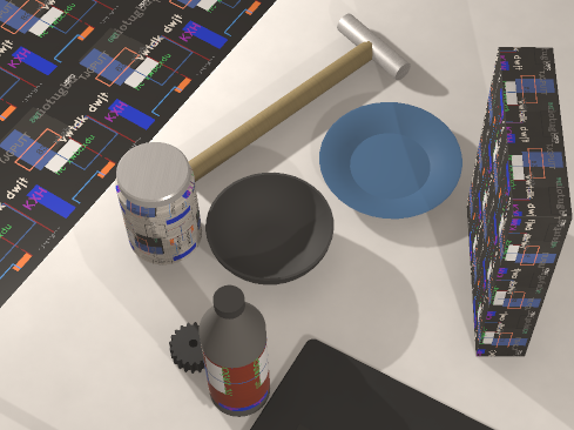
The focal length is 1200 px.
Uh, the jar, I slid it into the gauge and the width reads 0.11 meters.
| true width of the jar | 0.11 meters. |
